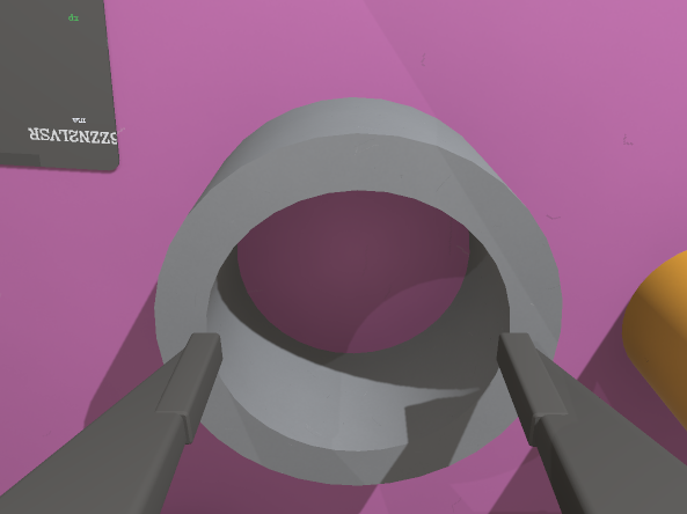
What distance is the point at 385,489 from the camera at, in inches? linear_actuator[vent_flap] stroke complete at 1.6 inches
9.1 inches from the camera.
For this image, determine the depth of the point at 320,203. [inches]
It's 7.1 inches away.
